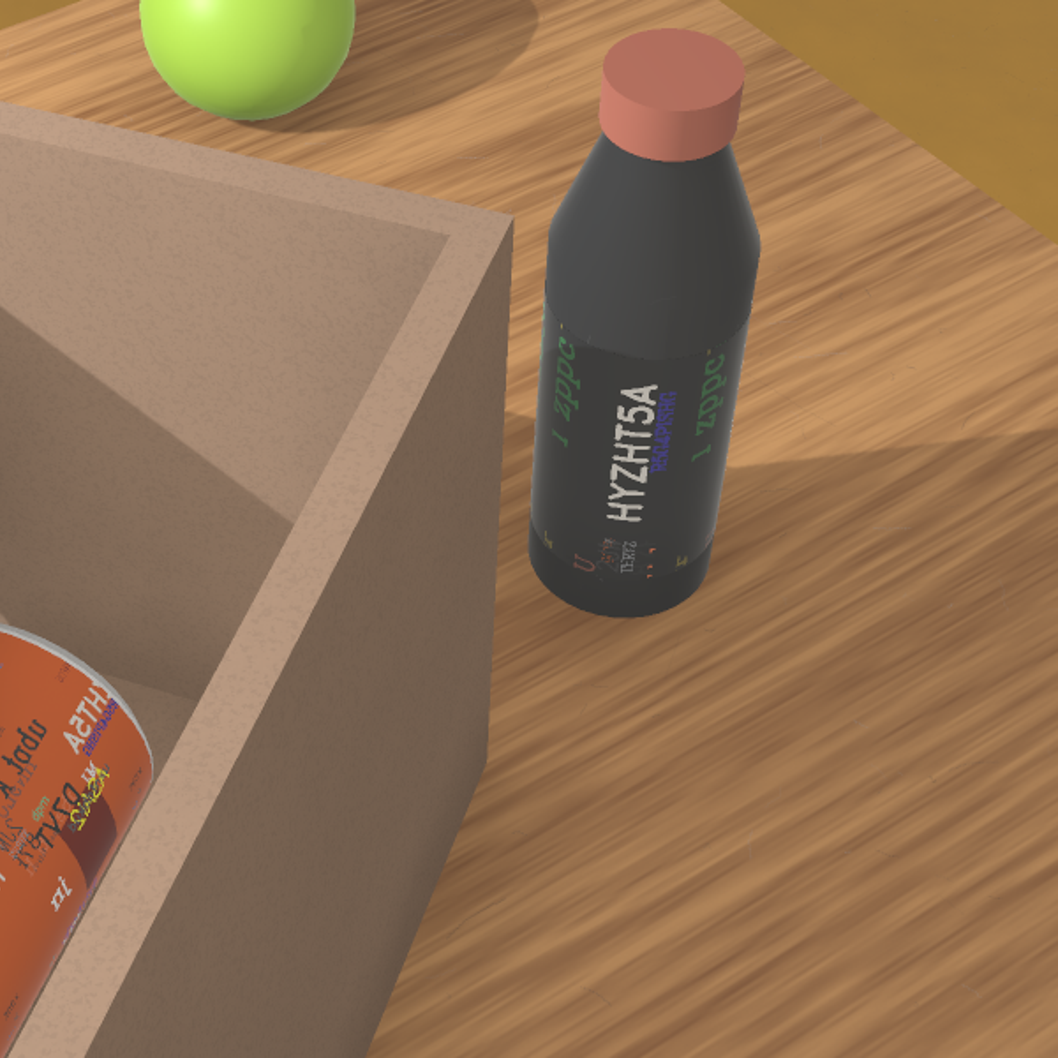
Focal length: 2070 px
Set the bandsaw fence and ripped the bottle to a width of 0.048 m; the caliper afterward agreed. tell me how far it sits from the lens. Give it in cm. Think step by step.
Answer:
Real size = 4.8 cm, as given
Endpoints: (544, 307), (744, 338)
Size in the image = sqrt((744 - 544)^2 + (338 - 307)^2) = 202 px
Depth = focal length * real size / size in the image = 2070 * 4.8 / 202 = 49.2 cm
